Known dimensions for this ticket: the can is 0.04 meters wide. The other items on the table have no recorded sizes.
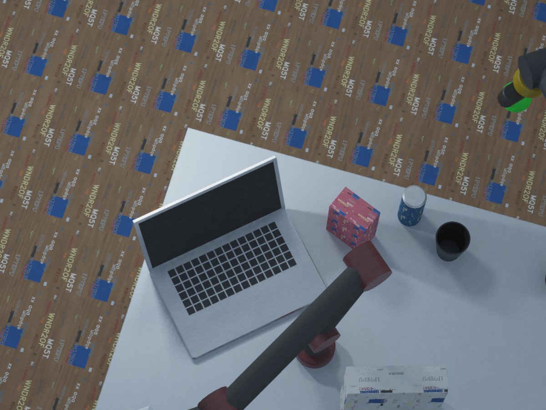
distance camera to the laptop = 2.89 meters
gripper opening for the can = 0.04 meters
